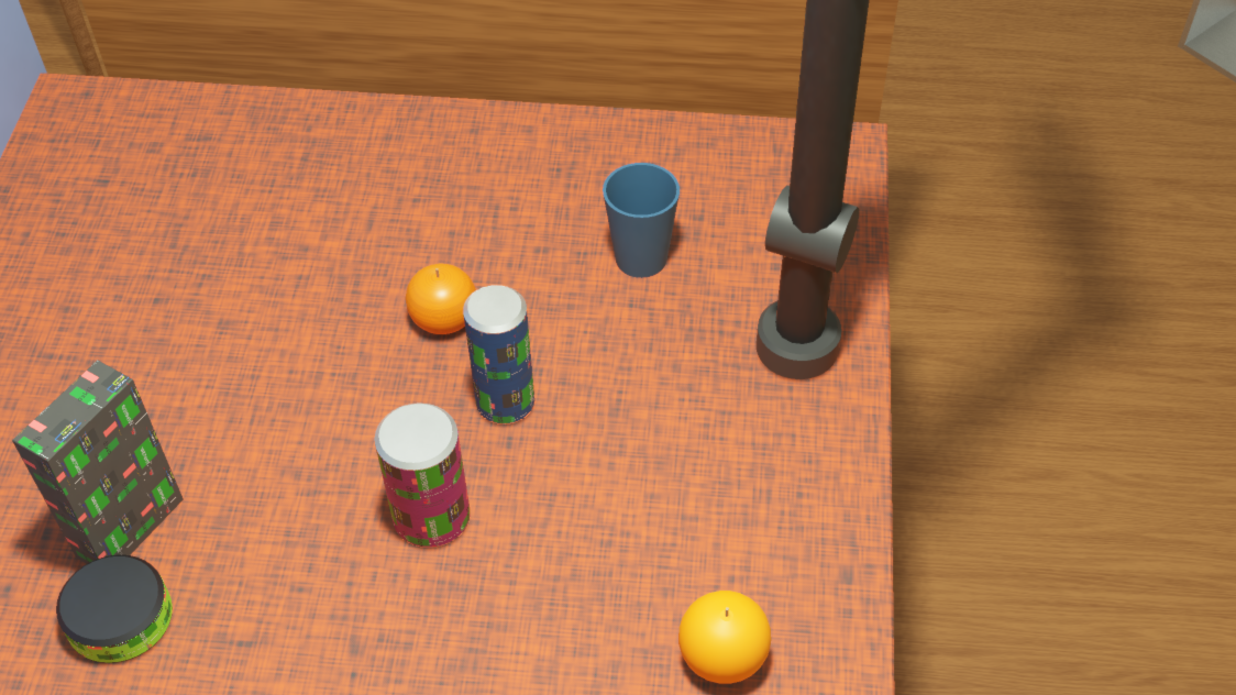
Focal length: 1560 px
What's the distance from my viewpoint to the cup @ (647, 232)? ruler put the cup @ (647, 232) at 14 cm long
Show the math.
Actual size = 14.0 cm (from the question)
Edges: (641, 163), (641, 277)
Apparent size = 277 - 163 = 114 px
Depth = focal length × actual size / apparent size = 1560 × 14.0 / 114 = 191.6 cm
